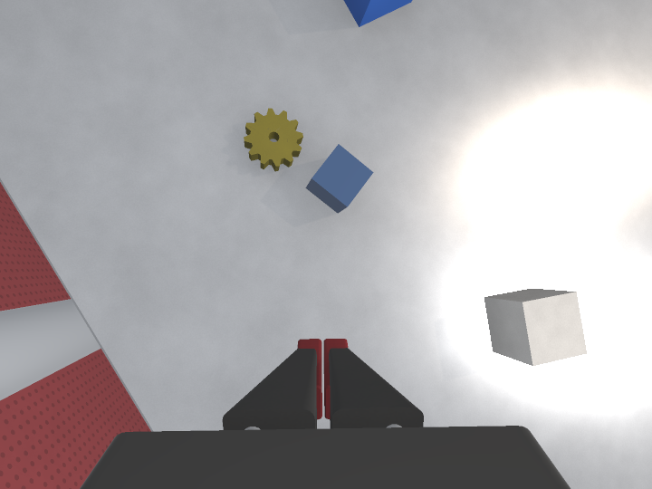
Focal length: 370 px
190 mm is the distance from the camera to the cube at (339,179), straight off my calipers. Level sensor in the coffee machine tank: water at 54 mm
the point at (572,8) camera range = 251 mm.
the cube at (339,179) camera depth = 190 mm.
